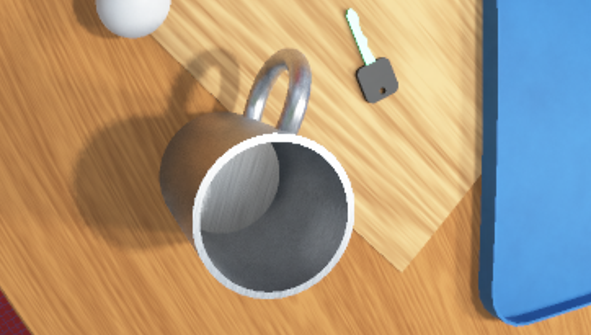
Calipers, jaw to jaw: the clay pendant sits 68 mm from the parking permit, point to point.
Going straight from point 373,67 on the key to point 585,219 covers 211 mm.
